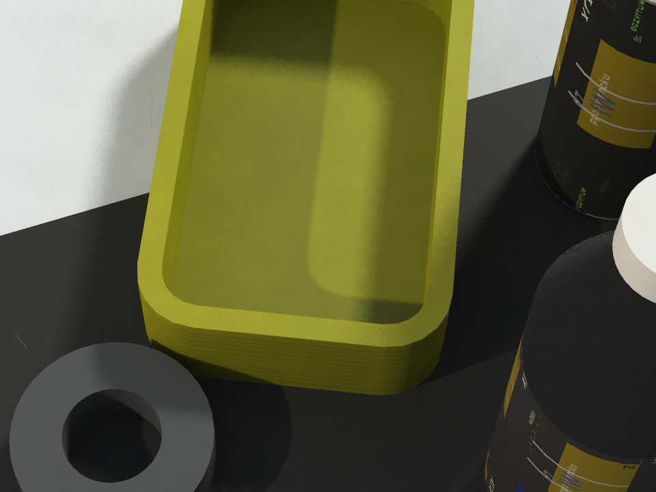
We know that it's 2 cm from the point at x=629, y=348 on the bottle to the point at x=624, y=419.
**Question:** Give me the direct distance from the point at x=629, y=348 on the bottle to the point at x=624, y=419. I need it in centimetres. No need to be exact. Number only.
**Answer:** 2

